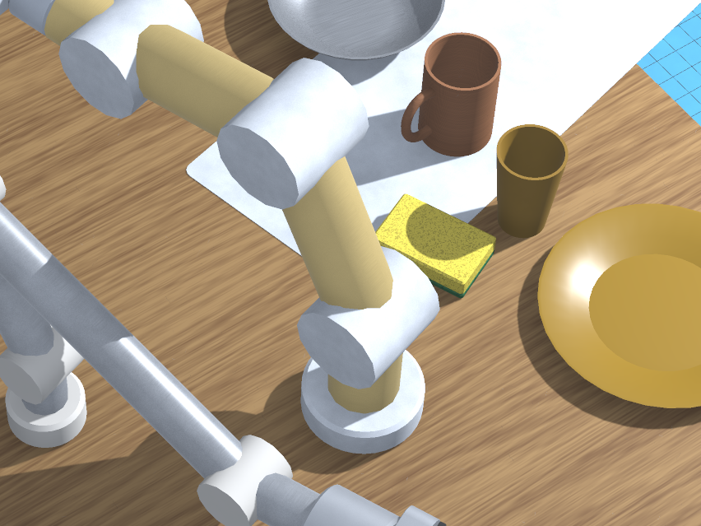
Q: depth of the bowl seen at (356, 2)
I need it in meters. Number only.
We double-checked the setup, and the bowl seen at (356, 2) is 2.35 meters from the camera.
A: 2.35
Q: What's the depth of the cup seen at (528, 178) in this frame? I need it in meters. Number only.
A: 2.1
